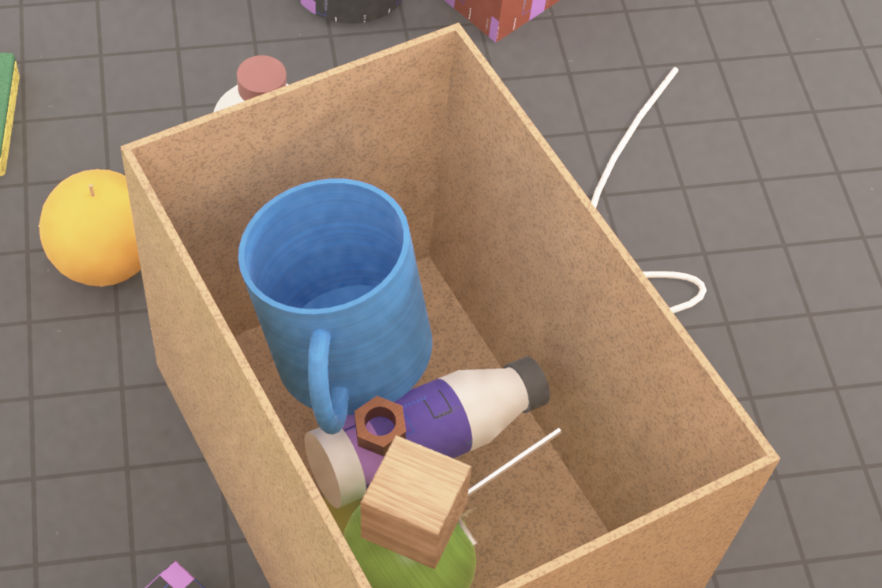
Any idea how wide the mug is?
Approximately 8.6 centimeters

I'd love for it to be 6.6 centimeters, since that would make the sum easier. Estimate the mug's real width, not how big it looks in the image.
Approximately 8.6 centimeters

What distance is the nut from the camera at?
Approximately 79.2 centimeters

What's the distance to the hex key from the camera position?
Approximately 77.9 centimeters

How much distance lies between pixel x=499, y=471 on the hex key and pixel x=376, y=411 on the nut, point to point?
Approximately 7.3 centimeters

